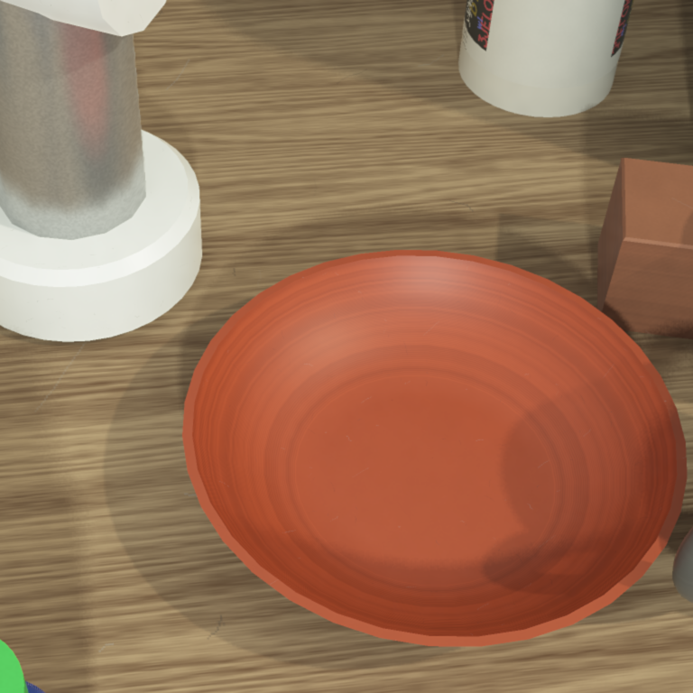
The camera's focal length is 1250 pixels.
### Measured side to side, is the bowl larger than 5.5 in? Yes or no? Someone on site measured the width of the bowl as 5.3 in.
no

